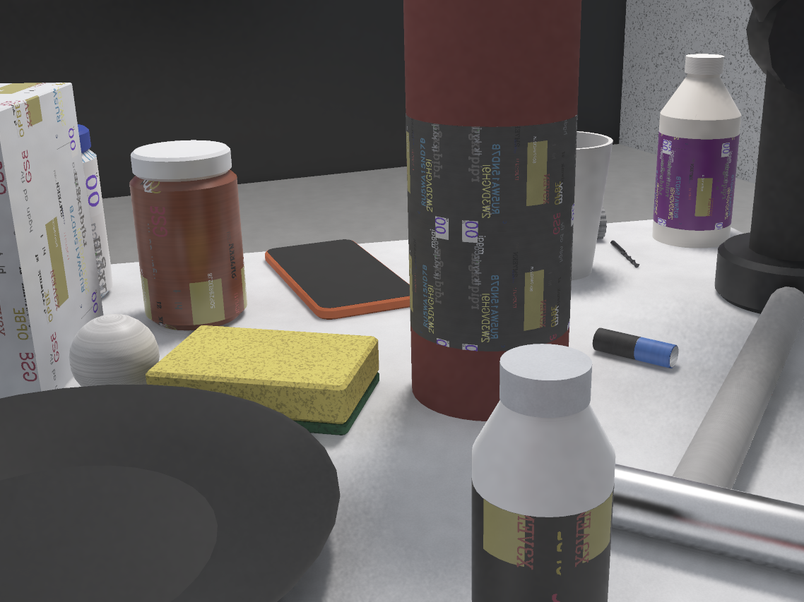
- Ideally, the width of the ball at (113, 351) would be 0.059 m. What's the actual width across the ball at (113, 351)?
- Around 0.045 m, I'd say.
